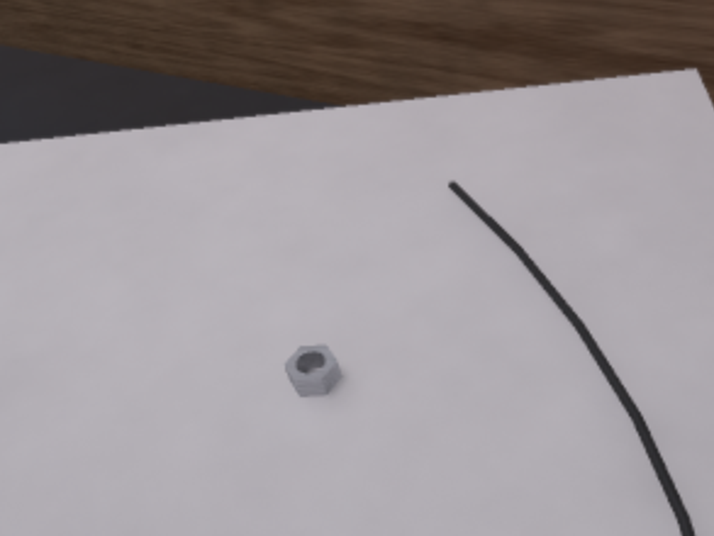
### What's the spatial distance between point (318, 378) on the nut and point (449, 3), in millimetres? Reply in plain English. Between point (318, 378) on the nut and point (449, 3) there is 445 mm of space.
From point (318, 378) on the nut to point (449, 3) it is 445 mm.

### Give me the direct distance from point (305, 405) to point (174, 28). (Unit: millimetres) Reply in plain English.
A string stretched from point (305, 405) to point (174, 28) would measure 623 mm.

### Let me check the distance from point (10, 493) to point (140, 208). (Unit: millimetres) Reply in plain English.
The direct distance between point (10, 493) and point (140, 208) works out to 143 mm.

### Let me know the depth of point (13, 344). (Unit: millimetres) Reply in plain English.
Along the camera's viewing axis, point (13, 344) is 325 mm out.

